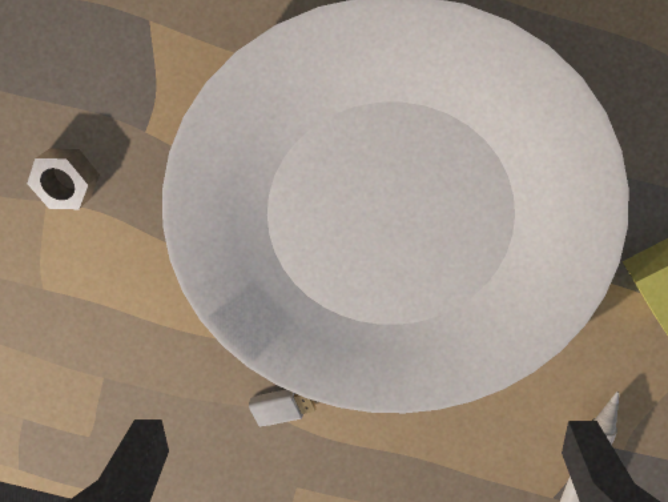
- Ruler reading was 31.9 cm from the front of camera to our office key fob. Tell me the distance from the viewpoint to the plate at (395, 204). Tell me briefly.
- That's 28.8 cm.
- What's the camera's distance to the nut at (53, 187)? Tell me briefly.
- Looks like 29.7 cm.
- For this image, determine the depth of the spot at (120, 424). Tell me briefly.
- The spot at (120, 424) sits about 38.2 cm away.
